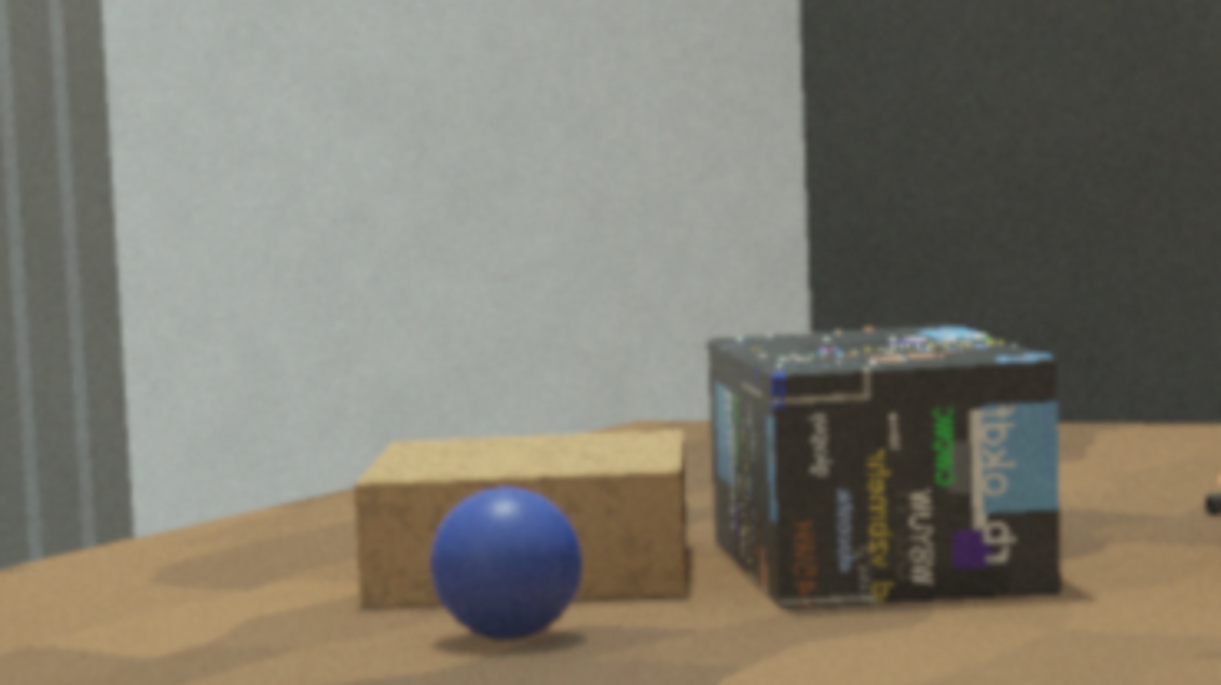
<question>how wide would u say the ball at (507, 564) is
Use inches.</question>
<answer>1.5 in or so.</answer>
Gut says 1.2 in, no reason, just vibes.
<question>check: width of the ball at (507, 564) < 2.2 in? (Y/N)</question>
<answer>Y</answer>
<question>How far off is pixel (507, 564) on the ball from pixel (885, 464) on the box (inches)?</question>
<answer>Looks like 4.5 in.</answer>
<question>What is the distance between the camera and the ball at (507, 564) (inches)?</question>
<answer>Looks like 31.3 in.</answer>
